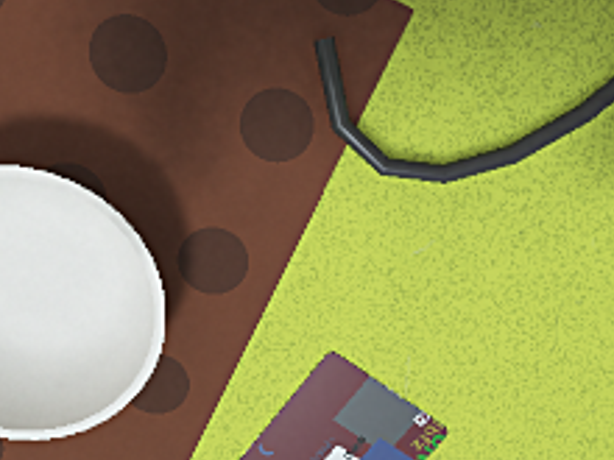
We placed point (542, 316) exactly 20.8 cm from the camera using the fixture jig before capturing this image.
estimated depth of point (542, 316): 20.8 cm
